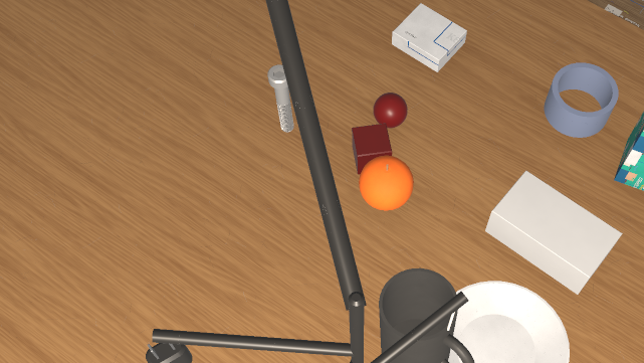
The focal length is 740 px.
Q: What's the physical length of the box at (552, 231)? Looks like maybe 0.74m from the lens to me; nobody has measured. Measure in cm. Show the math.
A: Distance ≈ 92.0 cm
Edges: (503, 197), (599, 264)
Span in pixels = √((599 - 503)² + (264 - 197)²) = 117 px
True span = distance · span in pixels / focal length = 92.0 · 117 / 740 = 14.5 cm
